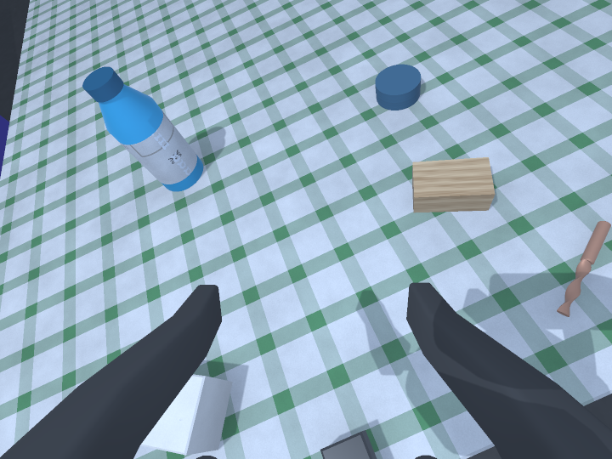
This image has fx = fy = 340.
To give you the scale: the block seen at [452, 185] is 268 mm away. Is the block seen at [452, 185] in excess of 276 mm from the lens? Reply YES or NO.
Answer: NO
